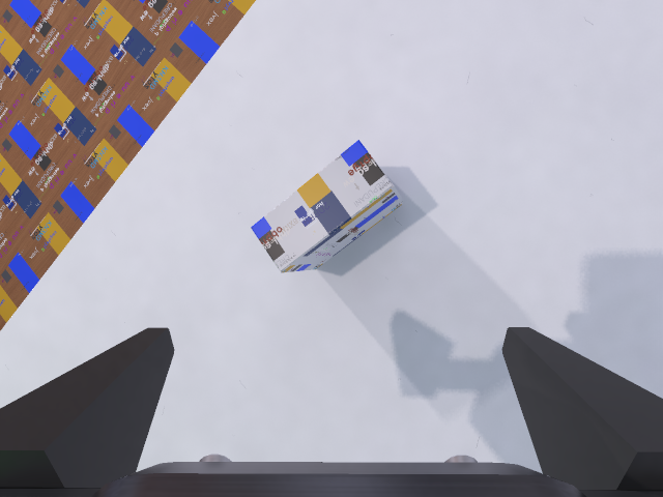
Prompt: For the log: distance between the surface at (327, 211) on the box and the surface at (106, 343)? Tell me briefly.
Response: About 0.218 m apart.

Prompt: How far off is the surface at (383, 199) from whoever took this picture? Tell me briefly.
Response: Somewhere near 0.198 m.

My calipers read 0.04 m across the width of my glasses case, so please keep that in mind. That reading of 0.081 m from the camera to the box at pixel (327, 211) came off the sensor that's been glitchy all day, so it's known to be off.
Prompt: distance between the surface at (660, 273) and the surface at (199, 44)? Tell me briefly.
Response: Around 1.224 m, point to point.

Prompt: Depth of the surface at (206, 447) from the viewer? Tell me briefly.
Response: It's 0.276 m away.

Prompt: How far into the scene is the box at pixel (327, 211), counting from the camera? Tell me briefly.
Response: It's 0.195 m away.

